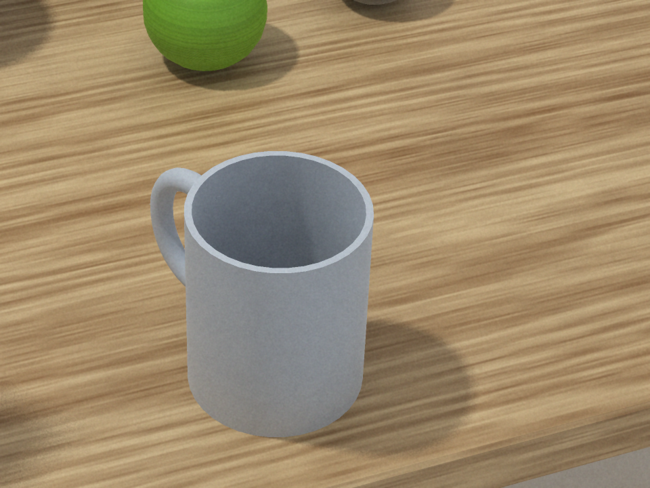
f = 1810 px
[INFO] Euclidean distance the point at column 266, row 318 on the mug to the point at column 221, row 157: 19.8 cm
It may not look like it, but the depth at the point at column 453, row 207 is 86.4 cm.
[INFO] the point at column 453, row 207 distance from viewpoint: 86.4 cm
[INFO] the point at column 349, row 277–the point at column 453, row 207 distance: 16.8 cm
